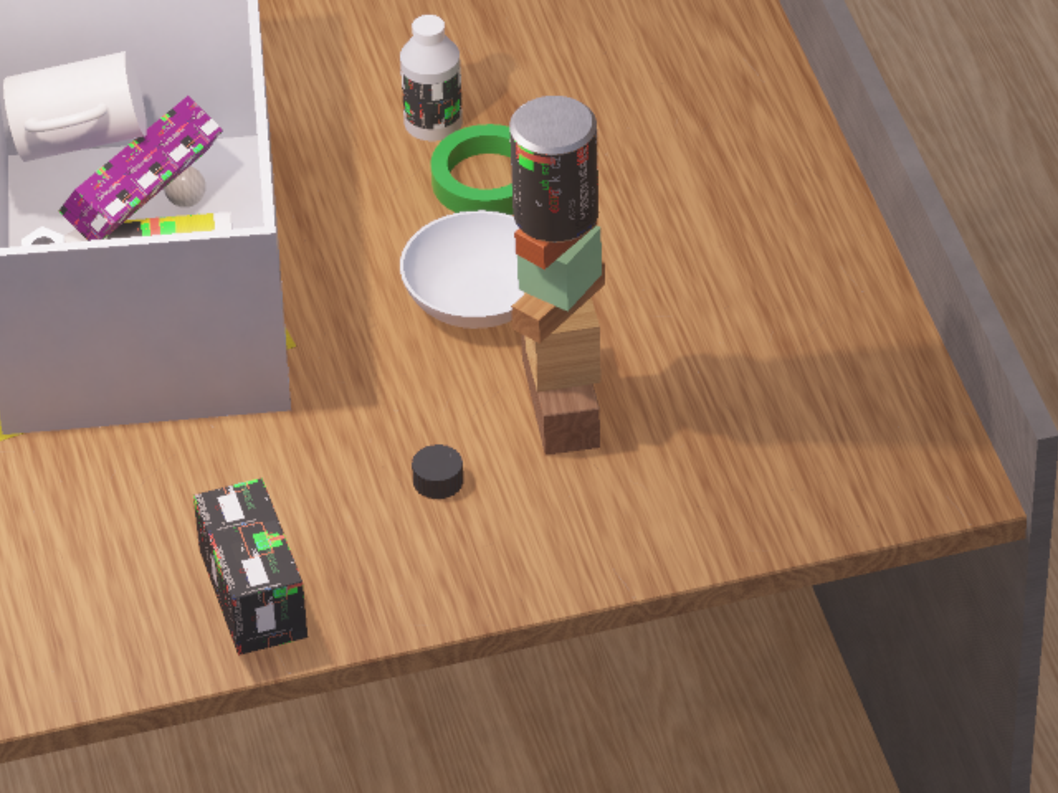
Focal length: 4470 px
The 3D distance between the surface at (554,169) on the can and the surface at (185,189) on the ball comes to 0.54 metres.
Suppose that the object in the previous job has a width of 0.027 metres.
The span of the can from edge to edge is 0.07 metres.
